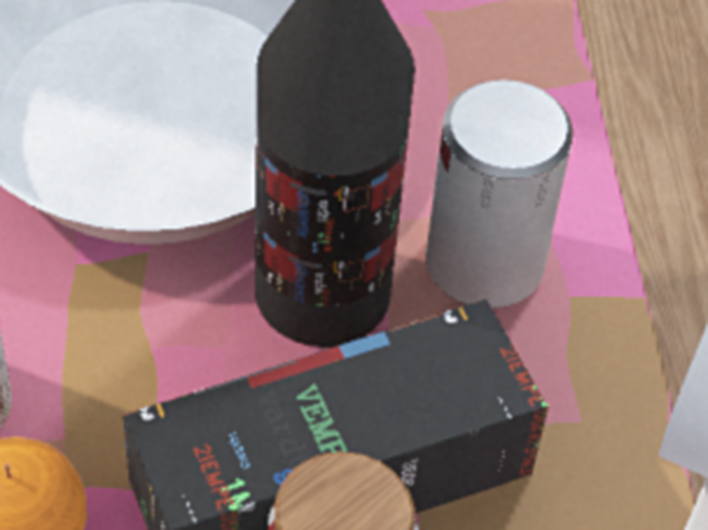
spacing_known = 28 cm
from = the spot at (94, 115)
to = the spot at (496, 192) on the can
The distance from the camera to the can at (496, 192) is 95.5 cm.
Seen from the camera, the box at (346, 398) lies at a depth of 92.4 cm.
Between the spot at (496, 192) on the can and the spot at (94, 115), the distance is 28 cm.
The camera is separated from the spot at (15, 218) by 106.3 cm.
